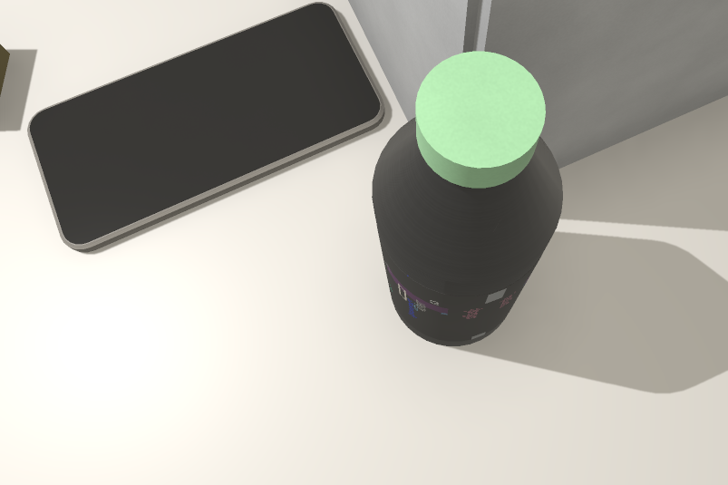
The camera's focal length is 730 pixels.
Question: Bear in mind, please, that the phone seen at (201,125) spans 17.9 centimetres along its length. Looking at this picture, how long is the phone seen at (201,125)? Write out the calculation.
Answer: Physical size = 17.9 cm (your figure)
So the length is 17.9 cm.
